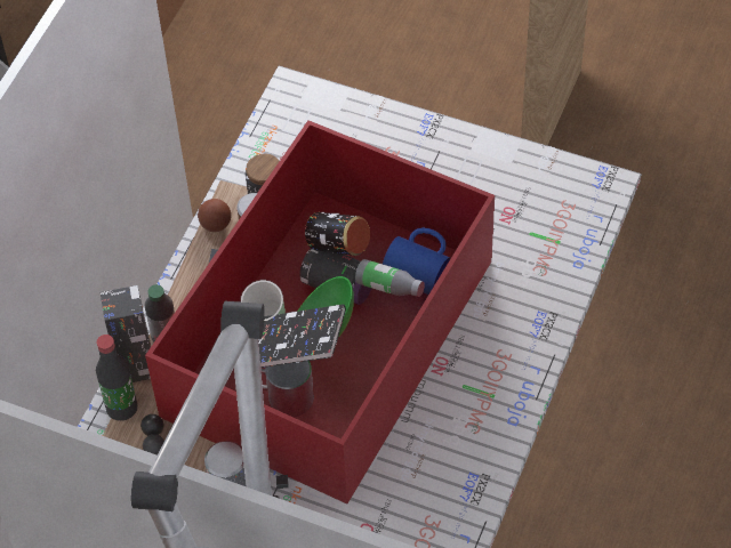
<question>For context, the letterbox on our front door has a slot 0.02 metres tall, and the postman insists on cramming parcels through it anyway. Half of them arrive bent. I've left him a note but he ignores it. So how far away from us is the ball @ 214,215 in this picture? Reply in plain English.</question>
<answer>Depth: 3.82 metres.</answer>
